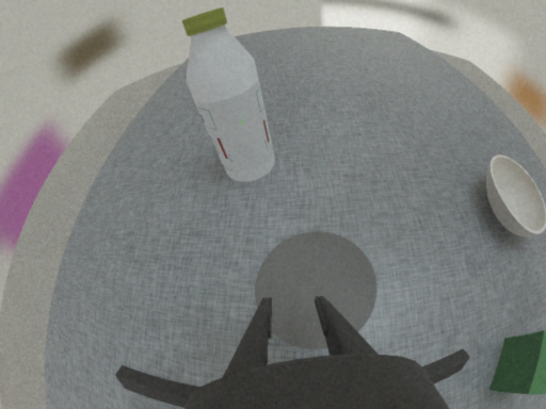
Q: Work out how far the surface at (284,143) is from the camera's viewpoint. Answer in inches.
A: 9.4 inches
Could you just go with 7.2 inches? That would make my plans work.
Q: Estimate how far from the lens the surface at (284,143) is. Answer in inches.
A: 9.4 inches
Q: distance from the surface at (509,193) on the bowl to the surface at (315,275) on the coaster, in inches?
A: 10.5 inches
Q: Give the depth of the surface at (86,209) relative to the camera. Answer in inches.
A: 9.5 inches
